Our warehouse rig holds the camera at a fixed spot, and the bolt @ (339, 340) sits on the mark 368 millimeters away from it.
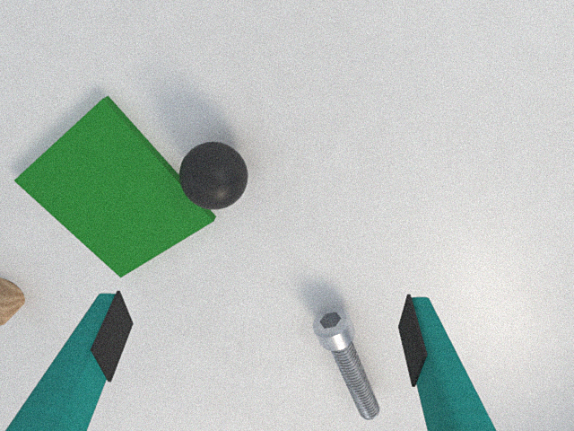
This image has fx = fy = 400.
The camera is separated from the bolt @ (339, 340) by 368 millimeters.
